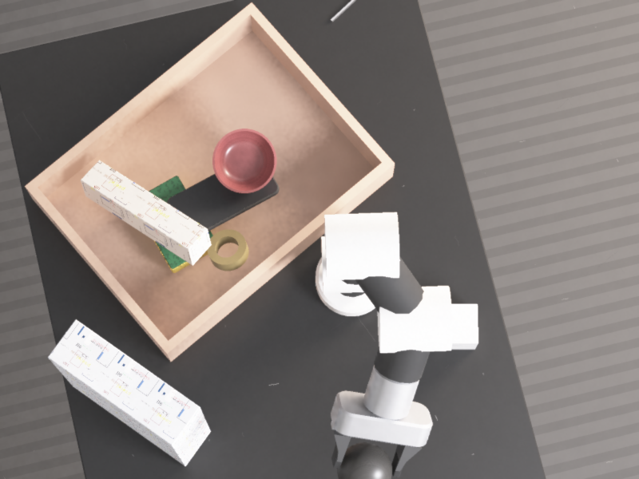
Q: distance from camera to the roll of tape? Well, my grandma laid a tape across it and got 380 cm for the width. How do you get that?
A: 380 cm can't be right, so I'll go by the picture.
Actual size: about 5.4 cm
Edges: (209, 257), (246, 242)
Apparent size = sqrt((246 - 209)^2 + (257 - 242)^2) = 40 px
Focal length: about 2010 px
Distance from the camera = focal length * actual size / apparent size = 2010 * 5.4 / 40 = 271.4 cm
